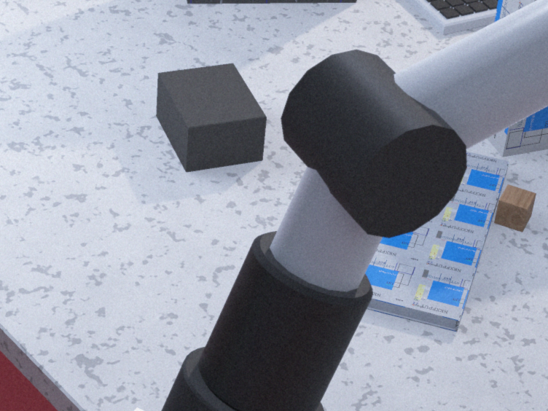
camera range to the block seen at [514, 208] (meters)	1.455
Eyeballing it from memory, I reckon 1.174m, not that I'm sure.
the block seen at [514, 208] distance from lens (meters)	1.455
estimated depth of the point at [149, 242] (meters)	1.413
